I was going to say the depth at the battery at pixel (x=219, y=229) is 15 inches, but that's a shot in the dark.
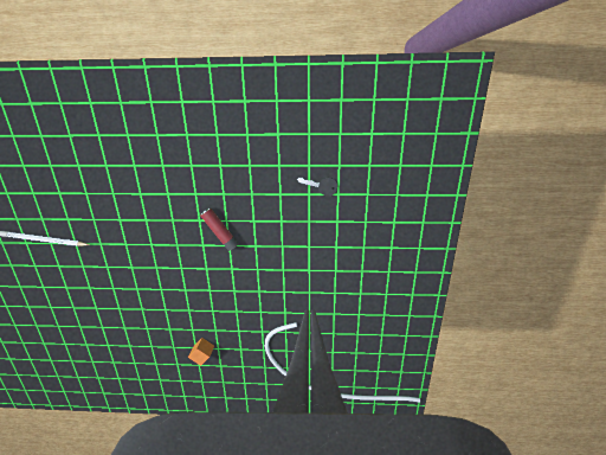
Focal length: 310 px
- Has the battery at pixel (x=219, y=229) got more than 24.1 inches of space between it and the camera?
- no
